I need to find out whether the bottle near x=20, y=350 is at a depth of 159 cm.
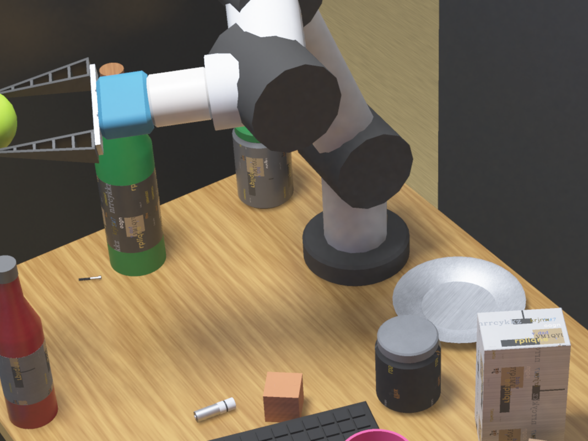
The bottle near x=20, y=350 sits 185 cm from the camera.
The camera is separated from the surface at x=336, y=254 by 211 cm.
